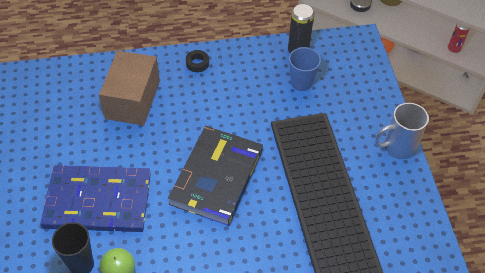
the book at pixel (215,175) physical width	0.14 m
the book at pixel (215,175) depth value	1.41 m
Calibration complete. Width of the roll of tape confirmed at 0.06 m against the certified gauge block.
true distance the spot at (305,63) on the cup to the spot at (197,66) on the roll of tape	0.28 m
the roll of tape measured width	0.06 m
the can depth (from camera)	1.7 m
